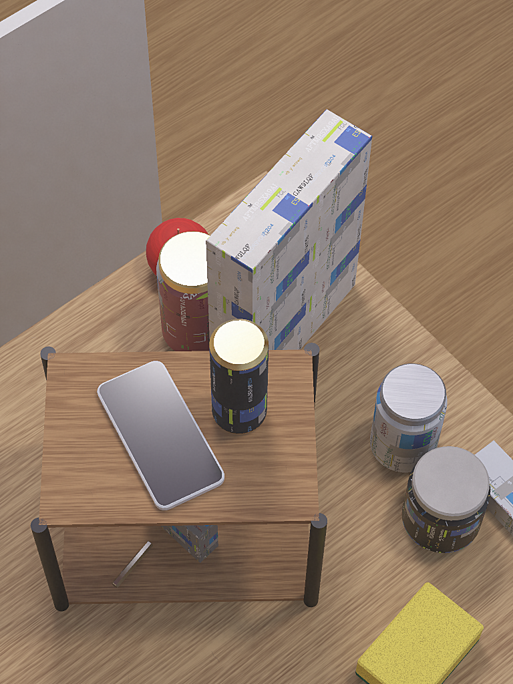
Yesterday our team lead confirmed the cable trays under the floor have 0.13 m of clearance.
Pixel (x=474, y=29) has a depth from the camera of 2.99 m.
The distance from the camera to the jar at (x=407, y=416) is 1.6 m.
